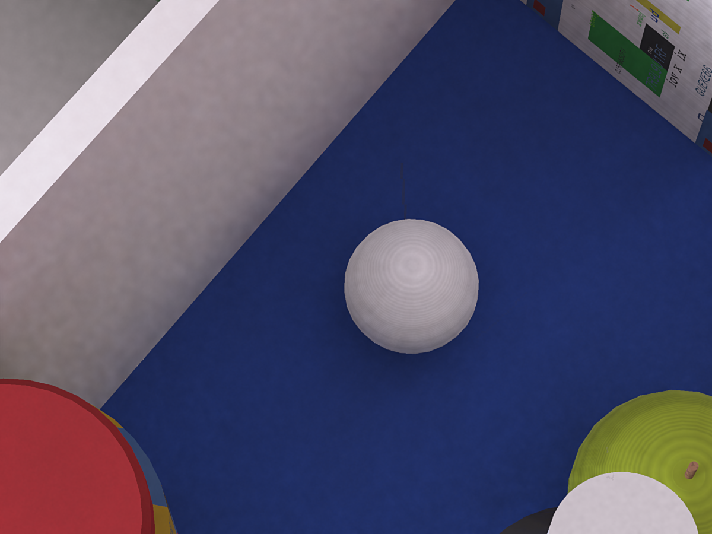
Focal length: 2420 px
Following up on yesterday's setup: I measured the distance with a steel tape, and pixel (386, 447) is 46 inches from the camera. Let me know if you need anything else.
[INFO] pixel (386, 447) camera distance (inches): 46
